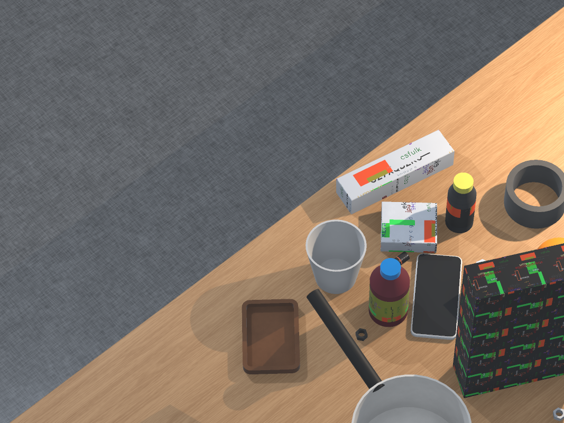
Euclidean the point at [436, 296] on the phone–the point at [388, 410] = 0.2 m
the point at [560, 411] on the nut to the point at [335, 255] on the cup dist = 0.4 m
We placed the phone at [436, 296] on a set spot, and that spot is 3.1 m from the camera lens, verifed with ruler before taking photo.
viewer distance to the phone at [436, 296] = 3.1 m
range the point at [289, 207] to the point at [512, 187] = 1.2 m
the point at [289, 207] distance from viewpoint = 4.3 m
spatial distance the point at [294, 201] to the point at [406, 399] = 1.4 m
